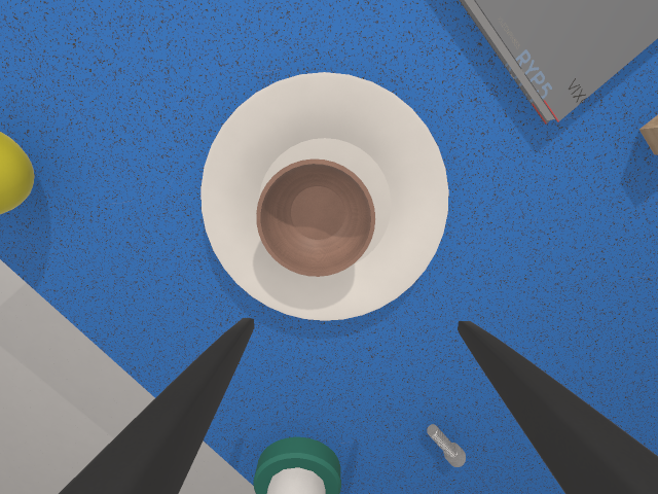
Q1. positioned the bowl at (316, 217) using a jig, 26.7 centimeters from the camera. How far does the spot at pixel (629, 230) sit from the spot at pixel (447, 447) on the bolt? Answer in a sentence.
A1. A string stretched from the spot at pixel (447, 447) on the bolt to the spot at pixel (629, 230) would measure 29.1 centimeters.

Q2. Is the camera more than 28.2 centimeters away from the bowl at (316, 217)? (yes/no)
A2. no

